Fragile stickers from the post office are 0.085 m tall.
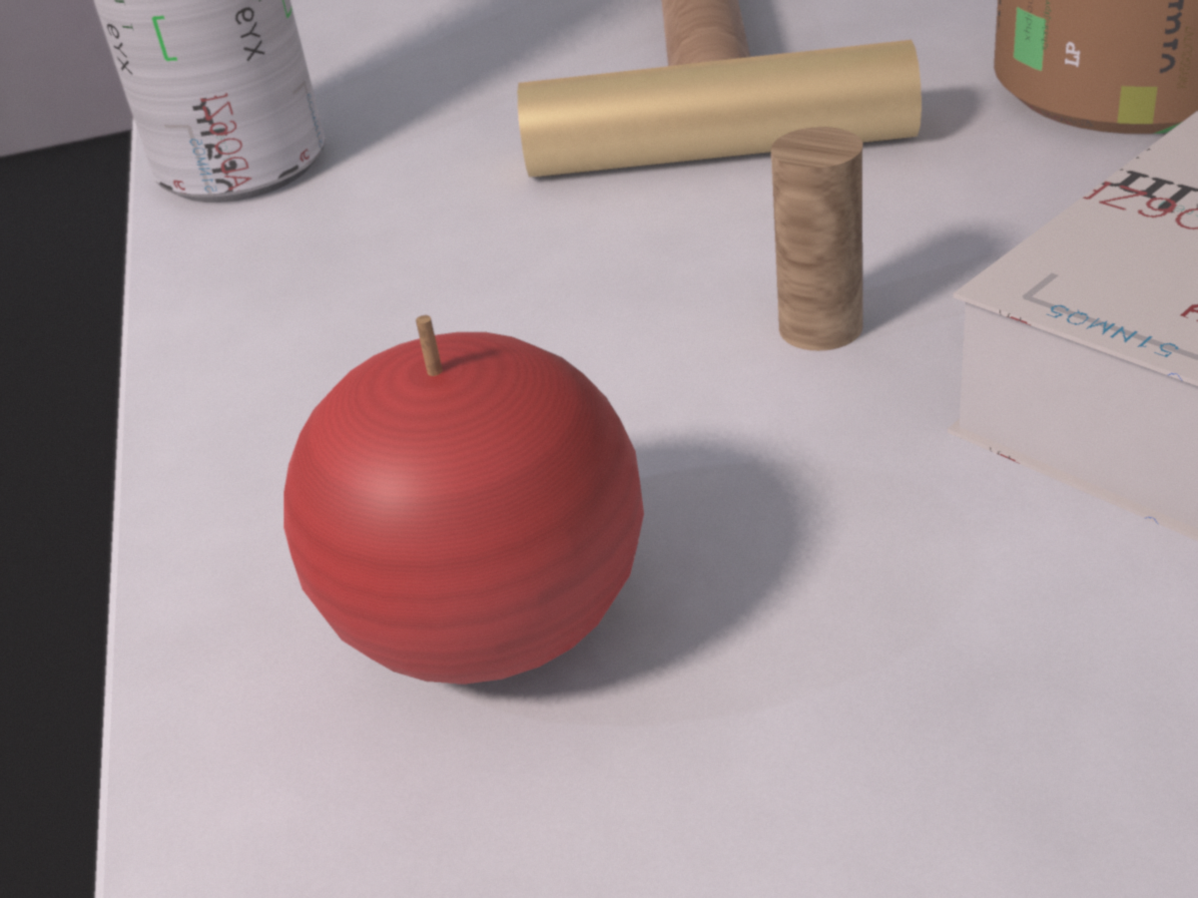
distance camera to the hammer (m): 0.387
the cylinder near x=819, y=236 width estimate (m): 0.019
